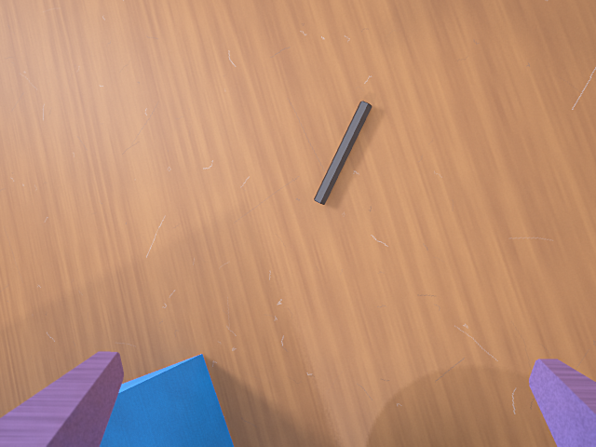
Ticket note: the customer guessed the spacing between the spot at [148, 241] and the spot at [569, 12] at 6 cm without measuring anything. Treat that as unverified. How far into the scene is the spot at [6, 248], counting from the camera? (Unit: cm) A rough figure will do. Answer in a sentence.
The spot at [6, 248] sits 29 cm from the camera.
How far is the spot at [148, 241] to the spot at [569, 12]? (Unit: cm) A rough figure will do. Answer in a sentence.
As the crow flies, the spot at [148, 241] to the spot at [569, 12] is 23 cm.
